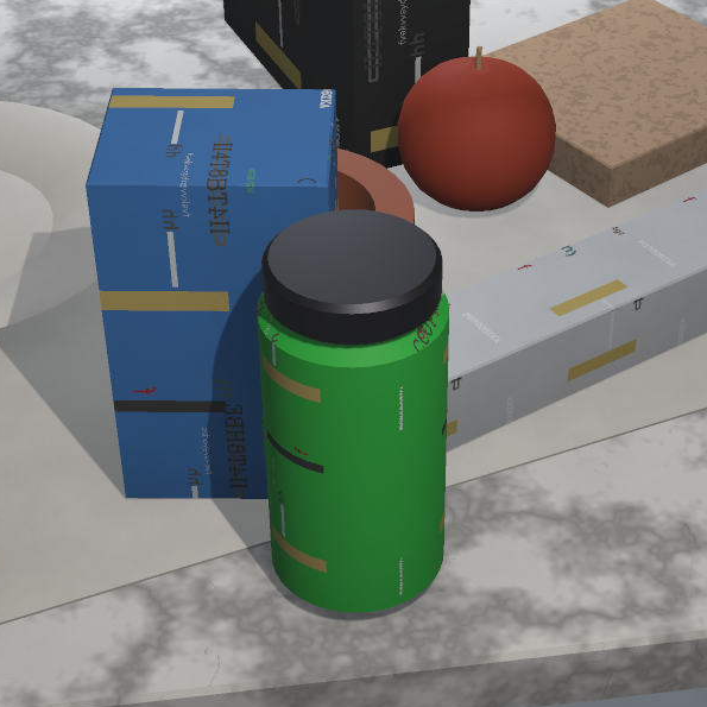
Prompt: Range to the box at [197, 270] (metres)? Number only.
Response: 0.582

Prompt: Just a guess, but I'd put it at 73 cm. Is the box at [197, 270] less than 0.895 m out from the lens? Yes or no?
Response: Yes.

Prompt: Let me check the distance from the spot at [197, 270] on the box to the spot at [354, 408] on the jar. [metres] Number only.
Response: 0.082

